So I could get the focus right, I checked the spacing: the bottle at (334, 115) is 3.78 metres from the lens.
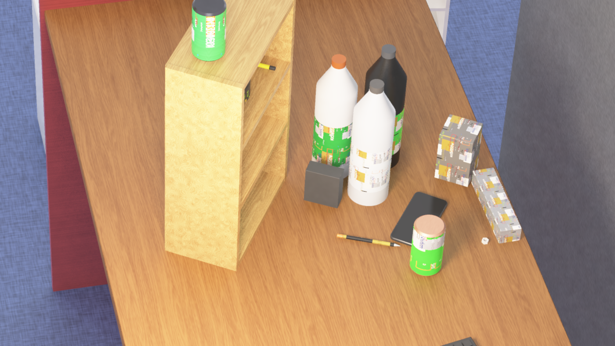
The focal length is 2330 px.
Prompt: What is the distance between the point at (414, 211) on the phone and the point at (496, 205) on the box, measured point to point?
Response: 0.13 metres

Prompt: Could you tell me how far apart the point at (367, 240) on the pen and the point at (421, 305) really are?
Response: 0.16 metres

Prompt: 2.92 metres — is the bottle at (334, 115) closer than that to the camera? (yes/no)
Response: no

